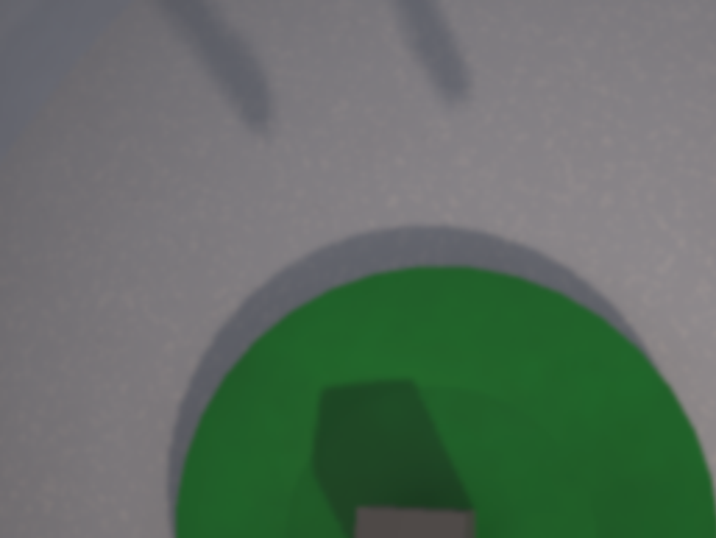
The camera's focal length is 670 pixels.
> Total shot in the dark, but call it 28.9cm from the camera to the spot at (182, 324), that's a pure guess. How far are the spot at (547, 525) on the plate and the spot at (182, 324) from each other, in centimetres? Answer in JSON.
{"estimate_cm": 20.5}
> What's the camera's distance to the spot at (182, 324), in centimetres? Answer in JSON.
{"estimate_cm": 34}
